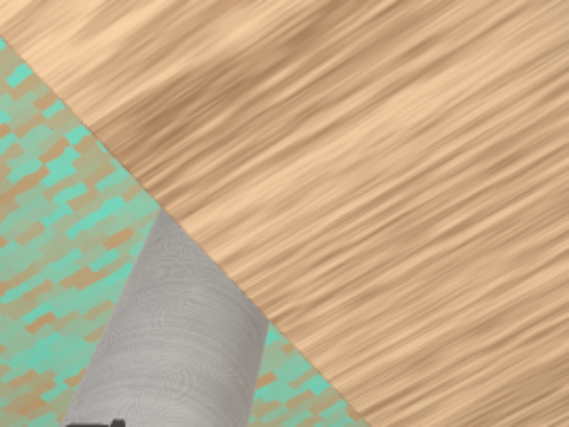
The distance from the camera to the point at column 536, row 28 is 12.6 inches.
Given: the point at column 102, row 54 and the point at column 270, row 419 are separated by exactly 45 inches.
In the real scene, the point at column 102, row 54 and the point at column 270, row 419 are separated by 45 inches, point to point.
